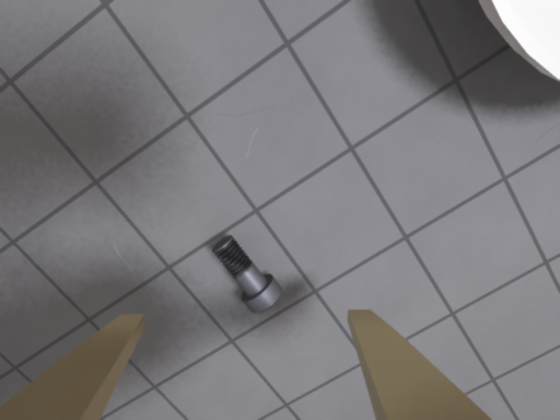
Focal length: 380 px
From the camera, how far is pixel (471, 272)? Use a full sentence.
The scene depth at pixel (471, 272) is 16.2 cm.
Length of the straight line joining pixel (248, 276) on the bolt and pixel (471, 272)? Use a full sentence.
The straight-line distance between pixel (248, 276) on the bolt and pixel (471, 272) is 9.4 cm.
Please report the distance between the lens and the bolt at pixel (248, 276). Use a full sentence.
Along the camera's viewing axis, the bolt at pixel (248, 276) is 14.6 cm out.
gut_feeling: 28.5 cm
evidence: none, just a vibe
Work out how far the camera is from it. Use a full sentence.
Along the camera's viewing axis, the bolt at pixel (248, 276) is 14.6 cm out.
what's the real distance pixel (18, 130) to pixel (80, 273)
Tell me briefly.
Straight-line distance, pixel (18, 130) to pixel (80, 273): 5.9 cm.
